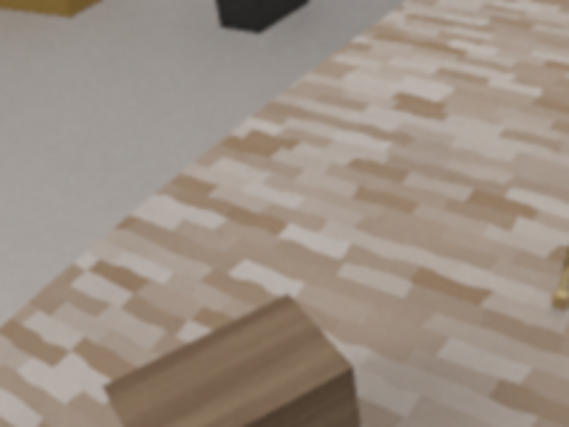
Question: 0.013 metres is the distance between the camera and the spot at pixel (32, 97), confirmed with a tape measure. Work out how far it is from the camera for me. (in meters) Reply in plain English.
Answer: 0.013 metres can't be right. It looks like about 2.019 metres.

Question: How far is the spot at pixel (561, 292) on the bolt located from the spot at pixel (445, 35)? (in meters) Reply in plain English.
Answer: About 0.221 metres, straight-line.

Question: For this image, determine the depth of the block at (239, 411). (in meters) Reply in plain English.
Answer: The depth is 0.181 metres.

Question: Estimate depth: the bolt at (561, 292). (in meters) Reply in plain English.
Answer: Roughly 0.232 metres.

